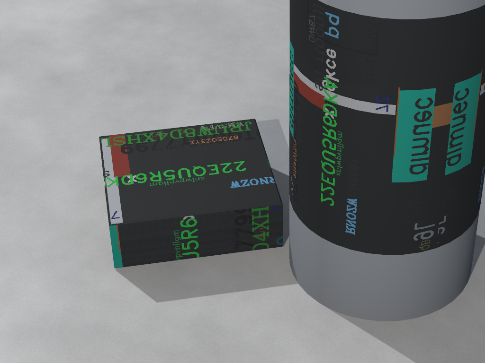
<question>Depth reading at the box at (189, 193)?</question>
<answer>approx. 20.7 in</answer>
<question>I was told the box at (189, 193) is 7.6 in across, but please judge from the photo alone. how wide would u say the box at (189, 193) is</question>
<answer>approx. 3.3 in</answer>
